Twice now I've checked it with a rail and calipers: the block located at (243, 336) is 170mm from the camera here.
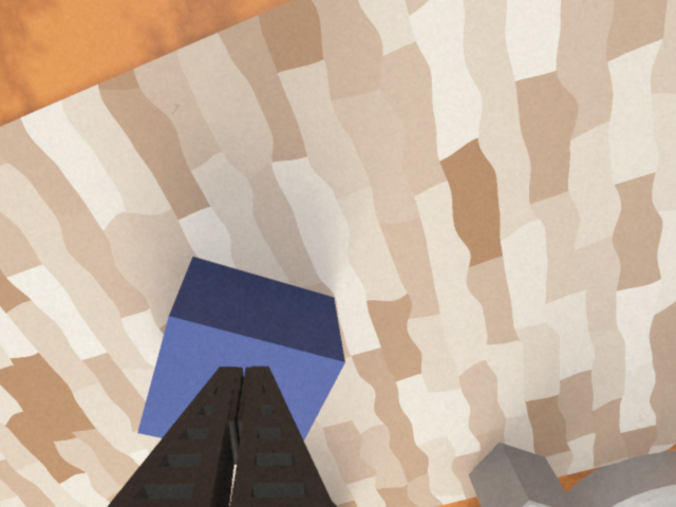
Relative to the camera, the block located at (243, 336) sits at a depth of 170mm.
